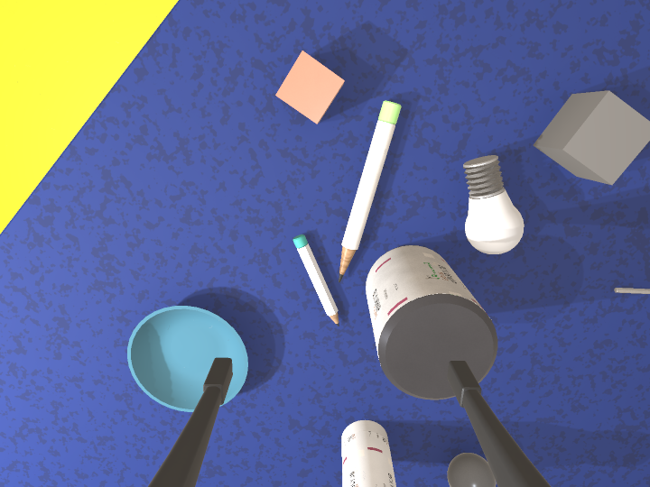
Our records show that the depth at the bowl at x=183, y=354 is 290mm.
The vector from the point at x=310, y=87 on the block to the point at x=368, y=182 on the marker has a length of 62mm.
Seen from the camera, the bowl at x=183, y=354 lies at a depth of 290mm.
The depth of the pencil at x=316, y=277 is 268mm.
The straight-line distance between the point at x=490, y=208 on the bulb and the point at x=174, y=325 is 210mm.
